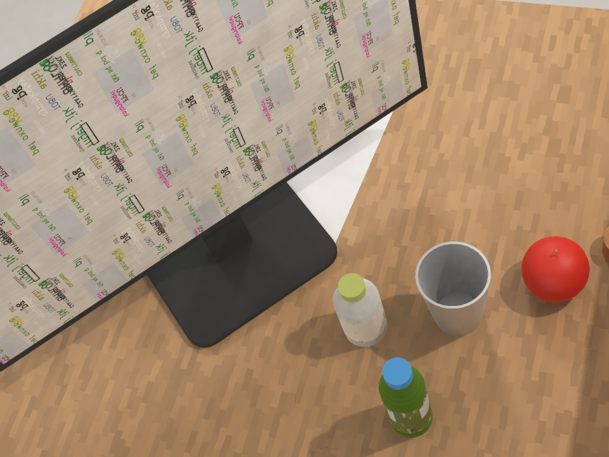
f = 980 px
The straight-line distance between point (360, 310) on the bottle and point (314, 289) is 0.135 m.
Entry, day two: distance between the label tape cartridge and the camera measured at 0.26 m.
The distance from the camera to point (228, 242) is 1.233 m.
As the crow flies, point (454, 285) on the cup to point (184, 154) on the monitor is 0.361 m.
